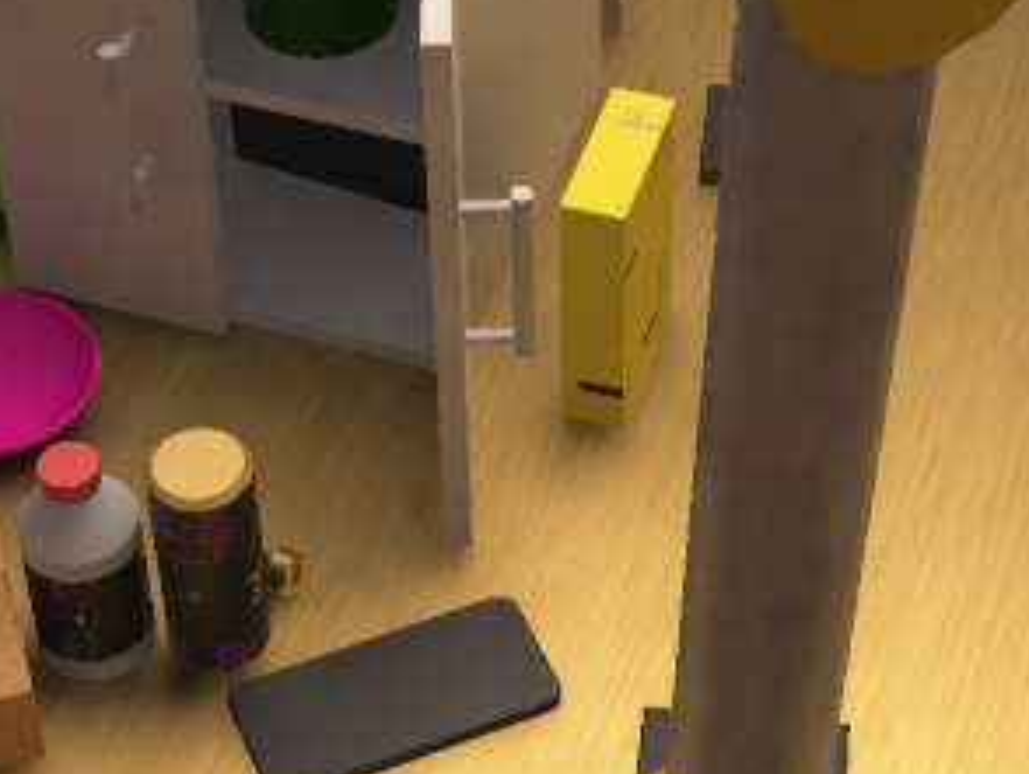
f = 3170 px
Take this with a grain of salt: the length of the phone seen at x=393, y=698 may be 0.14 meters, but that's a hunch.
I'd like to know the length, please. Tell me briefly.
0.16 meters end to end.

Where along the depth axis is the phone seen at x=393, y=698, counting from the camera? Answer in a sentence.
It's about 1.59 meters away.

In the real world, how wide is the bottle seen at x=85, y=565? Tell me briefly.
0.06 meters or so.

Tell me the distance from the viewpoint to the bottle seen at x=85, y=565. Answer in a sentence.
The camera is 1.55 meters from the bottle seen at x=85, y=565.

